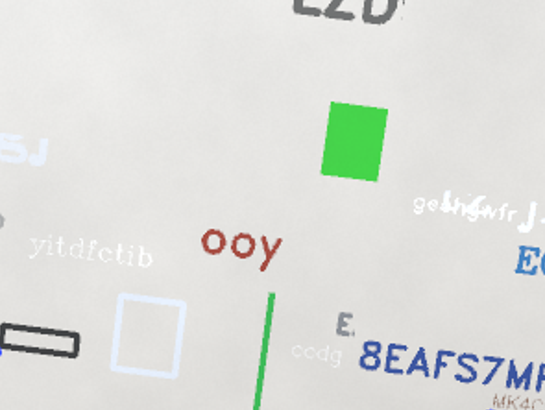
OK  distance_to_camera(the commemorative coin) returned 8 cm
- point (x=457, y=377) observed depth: 25 cm
